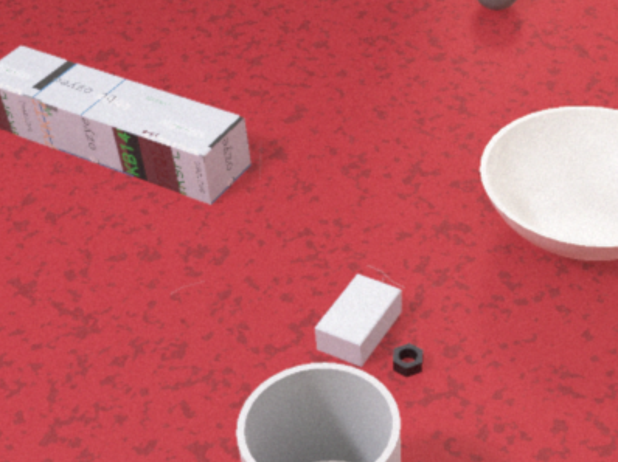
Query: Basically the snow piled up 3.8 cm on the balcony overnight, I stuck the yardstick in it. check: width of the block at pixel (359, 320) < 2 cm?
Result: no
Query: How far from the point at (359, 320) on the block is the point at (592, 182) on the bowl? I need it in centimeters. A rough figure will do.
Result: 20 cm
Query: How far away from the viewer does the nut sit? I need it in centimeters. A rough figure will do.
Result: 59 cm
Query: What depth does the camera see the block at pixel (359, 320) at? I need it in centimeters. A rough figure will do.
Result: 59 cm
